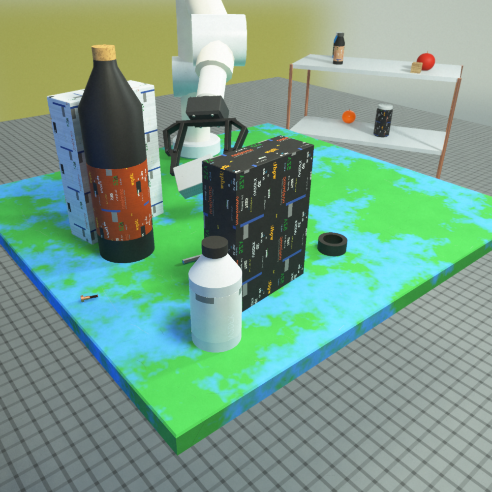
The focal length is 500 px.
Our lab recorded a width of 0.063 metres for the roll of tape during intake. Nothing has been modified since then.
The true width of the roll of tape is 0.063 metres.
